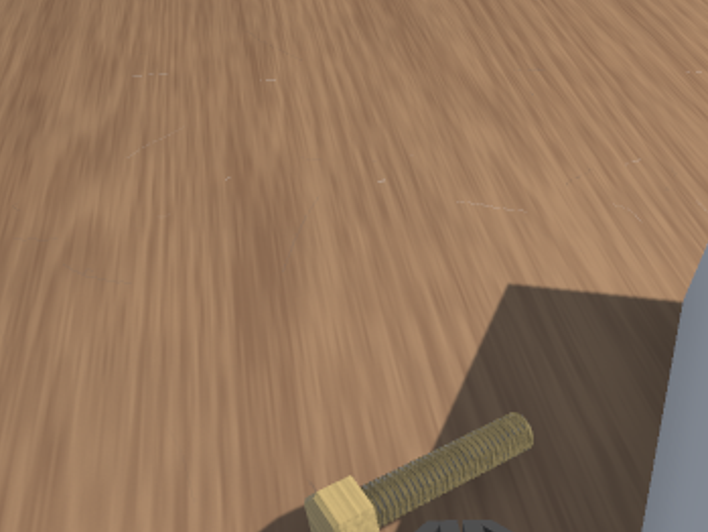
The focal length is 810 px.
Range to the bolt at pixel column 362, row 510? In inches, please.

approx. 7.7 in

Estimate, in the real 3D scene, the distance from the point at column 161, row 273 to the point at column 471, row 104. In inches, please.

approx. 7.4 in

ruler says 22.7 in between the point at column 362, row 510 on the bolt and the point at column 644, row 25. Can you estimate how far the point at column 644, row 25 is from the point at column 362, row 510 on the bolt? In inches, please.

22.7 in

